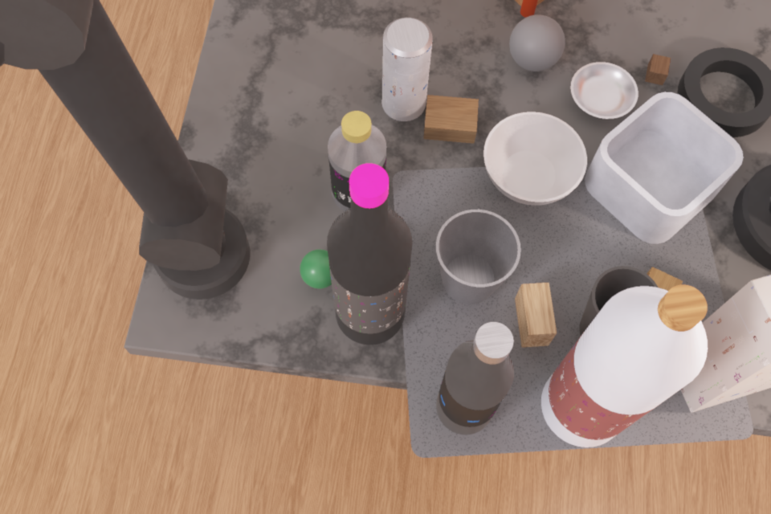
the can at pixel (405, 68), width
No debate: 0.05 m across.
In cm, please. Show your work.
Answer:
Real span ≈ 5.0 cm (your figure)
There's nothing to calculate: the width is 5.0 cm.
